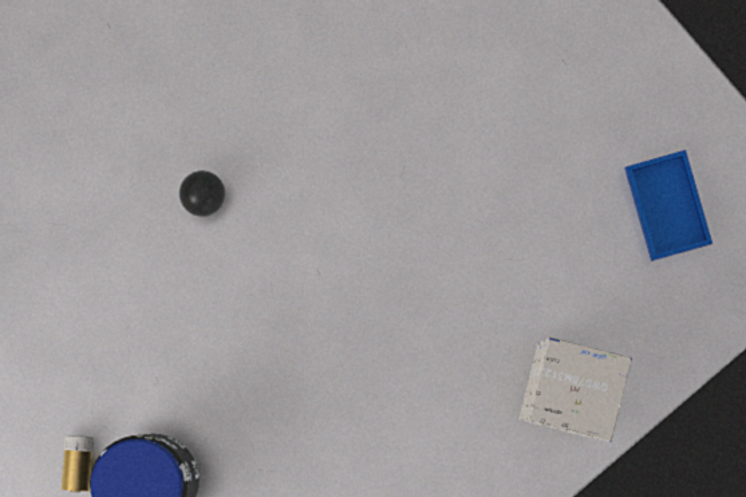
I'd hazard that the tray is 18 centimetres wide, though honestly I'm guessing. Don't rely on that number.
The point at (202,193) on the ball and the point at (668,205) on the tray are 43 centimetres apart.
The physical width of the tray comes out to 6 centimetres.
